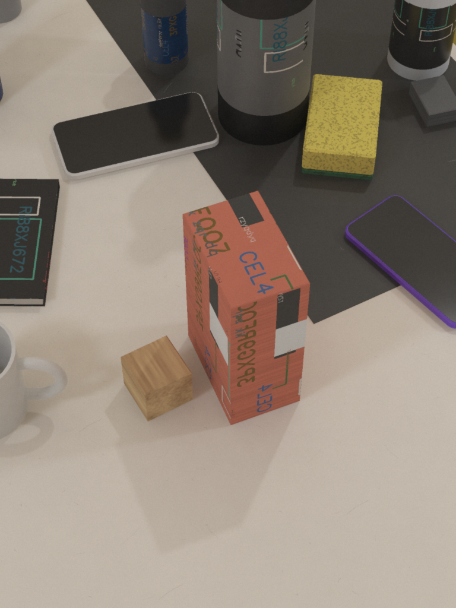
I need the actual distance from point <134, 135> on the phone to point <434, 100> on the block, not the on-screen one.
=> 11.5 in.
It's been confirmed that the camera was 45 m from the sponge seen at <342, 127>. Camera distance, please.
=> About 45 in, going by the photo. Is 45 m a typo?
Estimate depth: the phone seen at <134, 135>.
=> 46.1 in.
